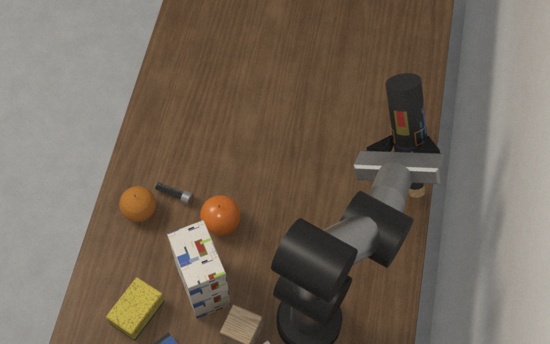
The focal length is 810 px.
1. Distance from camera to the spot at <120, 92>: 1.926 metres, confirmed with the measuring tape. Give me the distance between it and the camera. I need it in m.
1.926 metres
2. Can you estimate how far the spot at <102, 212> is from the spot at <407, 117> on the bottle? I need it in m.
about 0.459 metres
